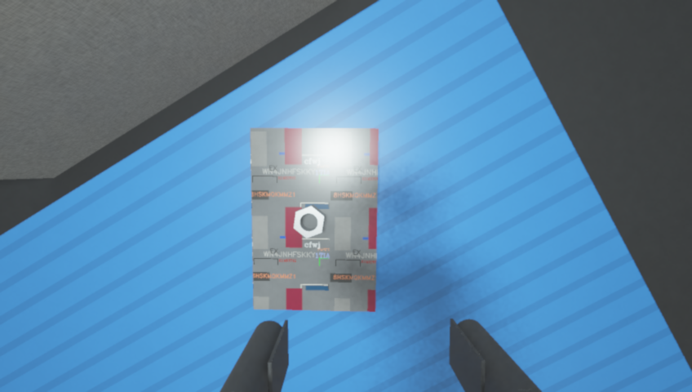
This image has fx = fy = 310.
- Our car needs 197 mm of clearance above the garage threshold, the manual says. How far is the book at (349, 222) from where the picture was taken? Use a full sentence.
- Measured from the camera, the book at (349, 222) is 371 mm away.
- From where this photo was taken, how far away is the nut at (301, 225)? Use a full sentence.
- Seen from the camera, the nut at (301, 225) lies at a depth of 360 mm.
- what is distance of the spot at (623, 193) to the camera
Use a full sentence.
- The distance from the camera to the spot at (623, 193) is 1003 mm.
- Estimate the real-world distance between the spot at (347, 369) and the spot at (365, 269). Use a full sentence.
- Taking depth into account, the spot at (347, 369) and the spot at (365, 269) are 134 mm apart.
